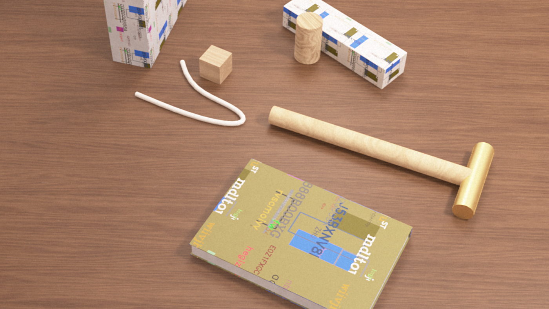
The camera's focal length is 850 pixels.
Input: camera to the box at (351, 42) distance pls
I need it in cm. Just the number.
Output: 120
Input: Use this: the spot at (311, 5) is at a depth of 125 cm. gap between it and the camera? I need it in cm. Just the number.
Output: 125
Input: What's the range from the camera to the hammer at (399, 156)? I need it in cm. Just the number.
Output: 109
